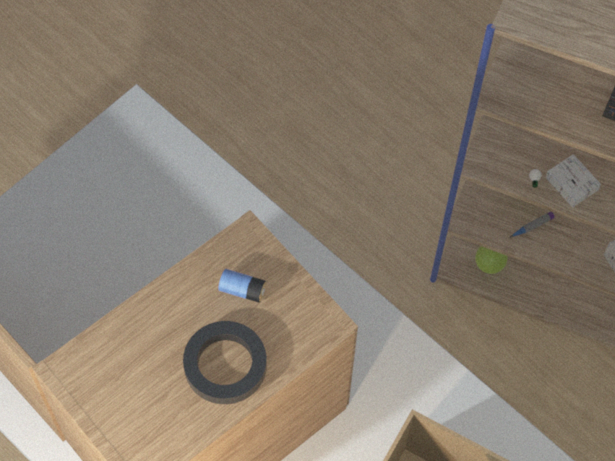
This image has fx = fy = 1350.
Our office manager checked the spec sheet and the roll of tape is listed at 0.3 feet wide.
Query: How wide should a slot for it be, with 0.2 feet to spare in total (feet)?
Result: 0.5 feet
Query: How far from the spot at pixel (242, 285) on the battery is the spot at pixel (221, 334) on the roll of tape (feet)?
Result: approximately 0.2 feet
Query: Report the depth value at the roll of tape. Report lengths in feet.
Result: approximately 4.9 feet
